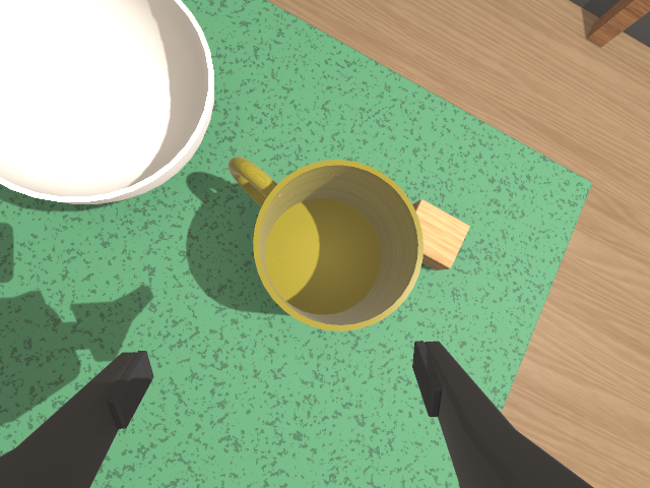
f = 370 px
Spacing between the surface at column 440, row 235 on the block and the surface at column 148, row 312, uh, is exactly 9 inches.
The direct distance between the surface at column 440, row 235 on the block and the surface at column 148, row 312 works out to 9 inches.
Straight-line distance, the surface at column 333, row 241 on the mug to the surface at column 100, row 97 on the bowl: 8.4 inches.
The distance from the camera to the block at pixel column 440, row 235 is 11.3 inches.
